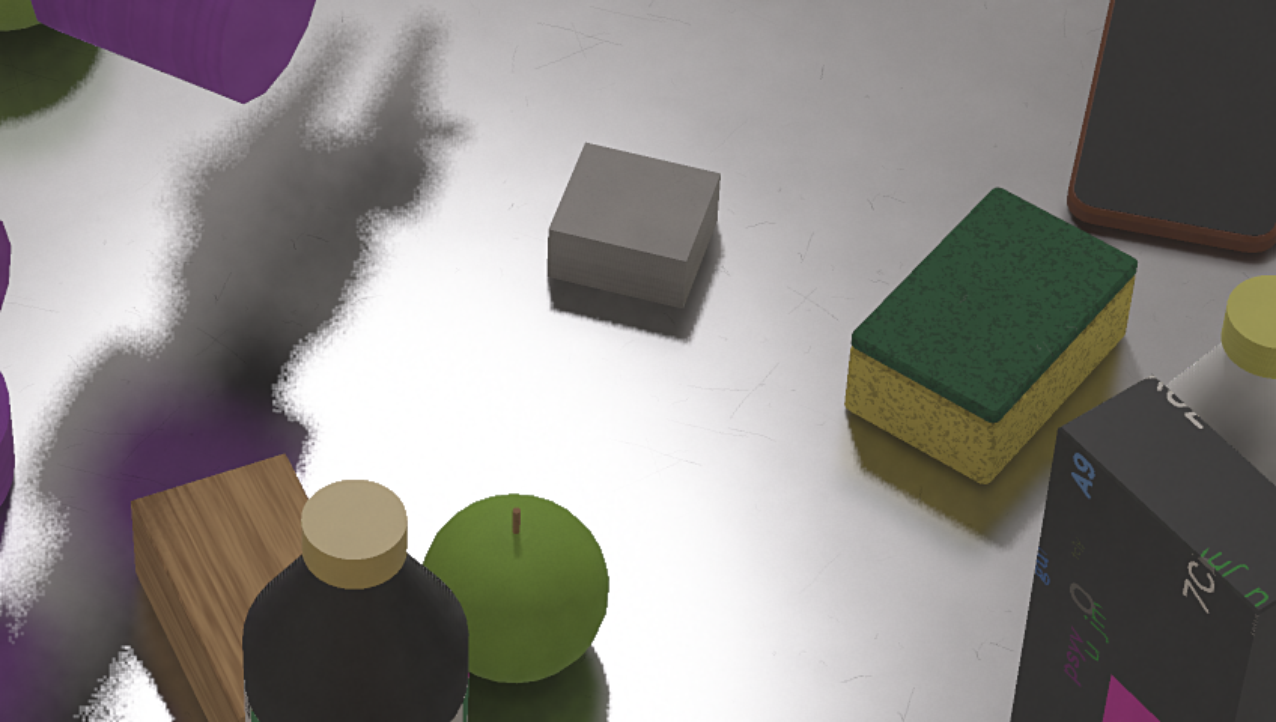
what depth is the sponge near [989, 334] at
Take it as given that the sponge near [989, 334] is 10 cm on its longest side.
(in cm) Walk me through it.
Real size = 10.0 cm (as stated)
Edges: (895, 435), (1083, 231)
Size in pixels = sqrt((1083 - 895)^2 + (435 - 231)^2) = 277 px
Focal length ≈ 4480 px
Depth = focal length * real size / size in pixels = 4480 * 10.0 / 277 = 161.7 cm
